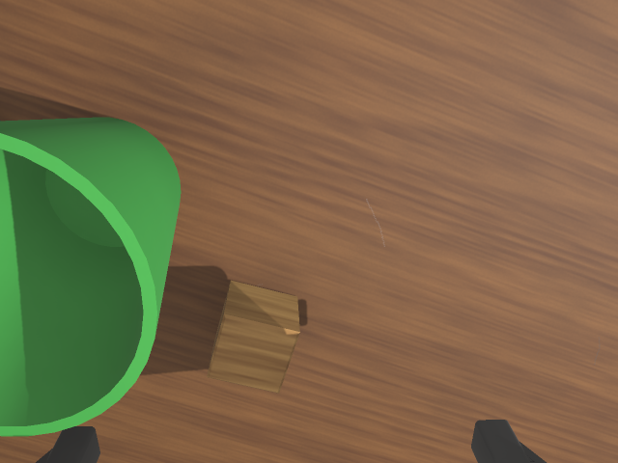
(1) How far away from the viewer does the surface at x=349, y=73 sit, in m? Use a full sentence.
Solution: The range from the camera to the surface at x=349, y=73 is 0.174 m.
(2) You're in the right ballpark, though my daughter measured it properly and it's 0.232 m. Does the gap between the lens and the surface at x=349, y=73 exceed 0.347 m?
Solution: Nope
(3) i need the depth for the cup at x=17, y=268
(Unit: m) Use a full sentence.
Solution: The camera sees the cup at x=17, y=268 at a depth of 0.206 m.
